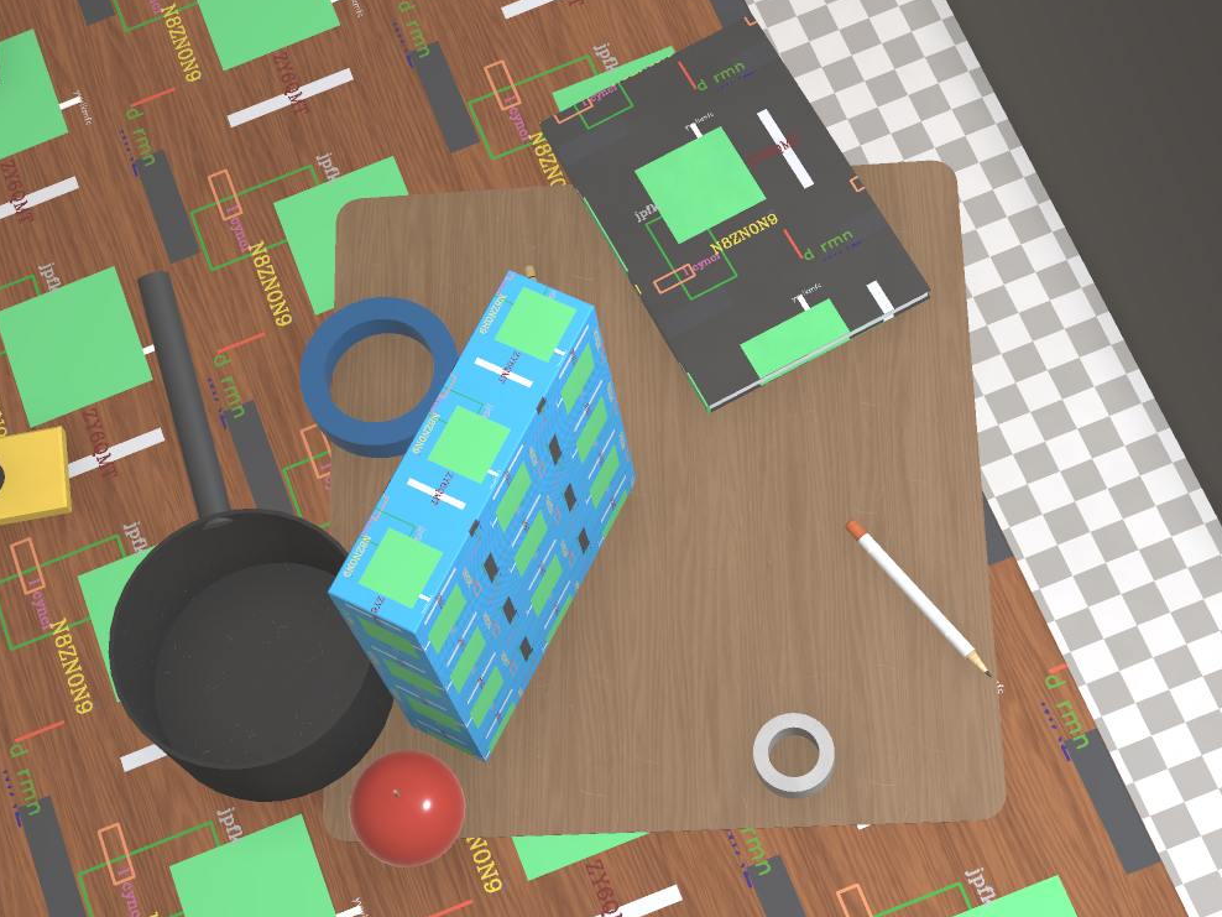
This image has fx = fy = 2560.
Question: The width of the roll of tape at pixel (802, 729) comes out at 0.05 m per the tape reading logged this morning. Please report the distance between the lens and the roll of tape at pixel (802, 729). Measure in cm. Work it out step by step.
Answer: Actual span = 5.0 cm (your figure)
Endpoints: (753, 756), (834, 756)
Apparent span = 834 - 753 = 81 px
Depth = focal length * actual span / apparent span = 2560 * 5.0 / 81 = 158.0 cm
